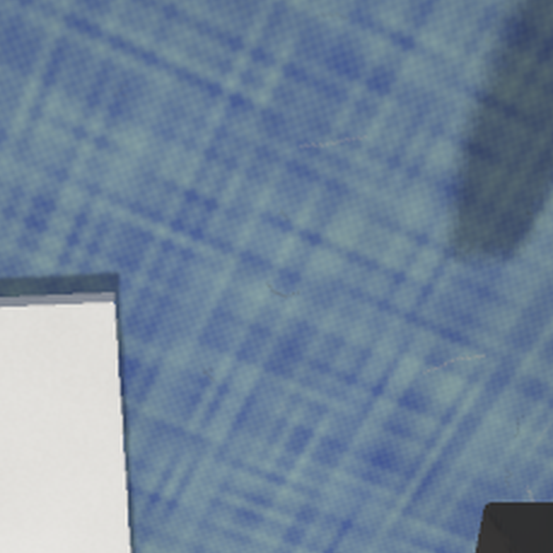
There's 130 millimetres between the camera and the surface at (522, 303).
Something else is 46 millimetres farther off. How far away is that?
176 millimetres
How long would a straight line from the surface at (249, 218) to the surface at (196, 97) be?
Roughly 17 millimetres
